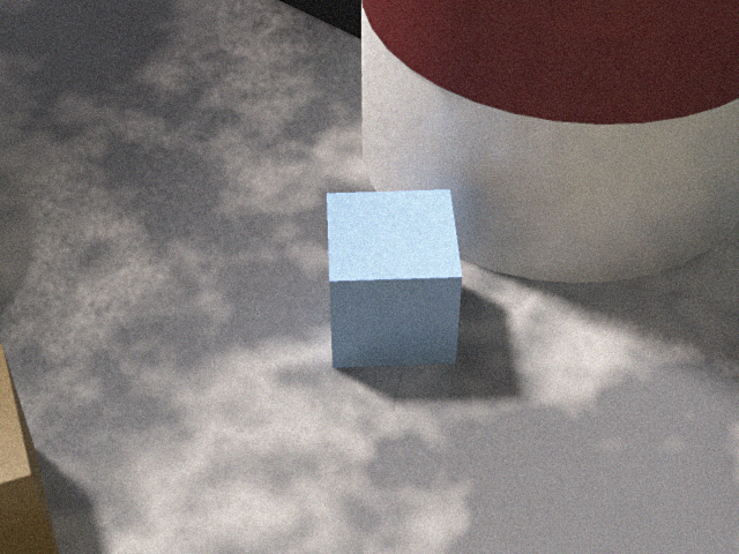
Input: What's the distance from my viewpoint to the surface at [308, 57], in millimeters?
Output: Roughly 300 millimeters
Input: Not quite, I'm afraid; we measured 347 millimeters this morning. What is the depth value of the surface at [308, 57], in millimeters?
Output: 347 millimeters
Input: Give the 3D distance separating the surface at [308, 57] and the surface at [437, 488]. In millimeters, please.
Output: Roughly 151 millimeters
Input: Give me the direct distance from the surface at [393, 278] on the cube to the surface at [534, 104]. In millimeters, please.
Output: Roughly 46 millimeters
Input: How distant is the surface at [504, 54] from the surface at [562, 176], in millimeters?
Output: Roughly 32 millimeters
